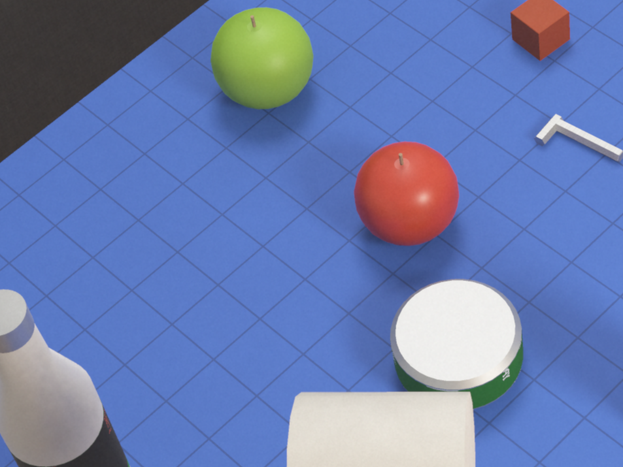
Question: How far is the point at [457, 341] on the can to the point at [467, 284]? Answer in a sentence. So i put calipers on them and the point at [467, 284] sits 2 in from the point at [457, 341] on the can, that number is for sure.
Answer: A string stretched from the point at [457, 341] on the can to the point at [467, 284] would measure 2 in.

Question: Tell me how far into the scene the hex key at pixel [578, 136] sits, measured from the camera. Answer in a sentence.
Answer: Relative to the camera, the hex key at pixel [578, 136] sits at a depth of 57.1 in.

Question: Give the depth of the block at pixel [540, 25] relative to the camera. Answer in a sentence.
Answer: Measured from the camera, the block at pixel [540, 25] is 58.7 in away.

